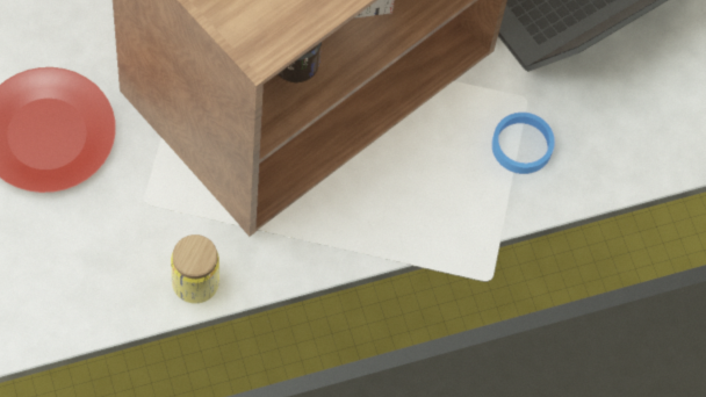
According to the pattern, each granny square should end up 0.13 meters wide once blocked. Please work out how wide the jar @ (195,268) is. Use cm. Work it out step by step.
Distance ≈ 306.1 cm
Edges: (171, 269), (218, 269)
Apparent size = 218 - 171 = 47 px
Focal length ≈ 2180 px
Actual size = distance * apparent size / focal length = 306.1 * 47 / 2180 = 6.6 cm
